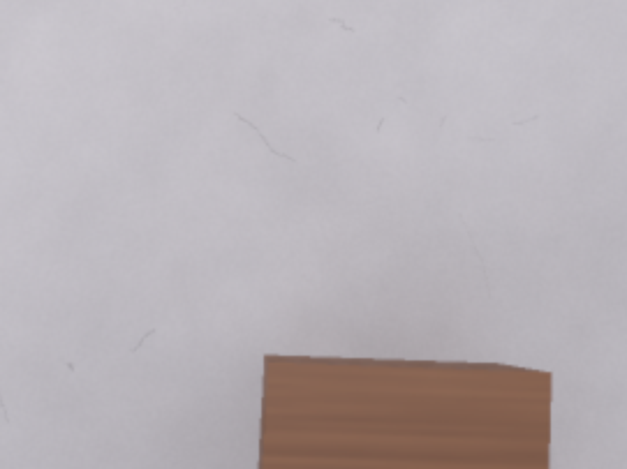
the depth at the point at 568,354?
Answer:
The point at 568,354 sits 0.275 m from the camera.
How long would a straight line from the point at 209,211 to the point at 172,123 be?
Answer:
A straight line from the point at 209,211 to the point at 172,123 would be 0.02 m long.
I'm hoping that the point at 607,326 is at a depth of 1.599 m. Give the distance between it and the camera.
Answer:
Relative to the camera, the point at 607,326 sits at a depth of 0.276 m.
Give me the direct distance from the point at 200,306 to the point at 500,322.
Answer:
The Euclidean distance from the point at 200,306 to the point at 500,322 measures 0.063 m.
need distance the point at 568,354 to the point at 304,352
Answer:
Measured in 3D, the distance from the point at 568,354 to the point at 304,352 is 0.056 m.
